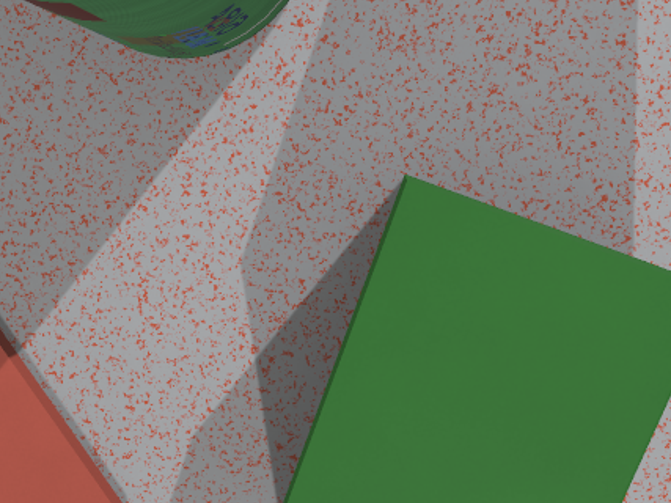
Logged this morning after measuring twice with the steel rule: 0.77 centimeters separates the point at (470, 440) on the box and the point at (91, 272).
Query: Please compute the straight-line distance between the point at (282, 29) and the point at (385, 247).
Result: 7.7 centimeters
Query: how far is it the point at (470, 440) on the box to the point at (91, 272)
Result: It looks closer to 11.1 centimeters, so I'd double-check that 0.77 centimeters.
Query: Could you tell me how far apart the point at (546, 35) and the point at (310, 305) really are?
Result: 8.6 centimeters
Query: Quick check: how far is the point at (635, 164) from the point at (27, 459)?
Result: 17.3 centimeters
